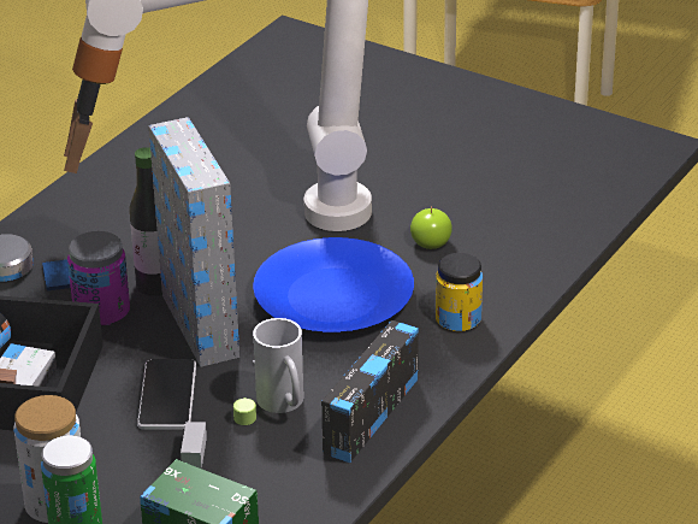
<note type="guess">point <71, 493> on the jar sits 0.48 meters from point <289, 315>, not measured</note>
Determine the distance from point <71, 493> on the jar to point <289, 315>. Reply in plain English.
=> Looks like 0.57 meters.
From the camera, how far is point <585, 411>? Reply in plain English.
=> Somewhere near 3.8 meters.
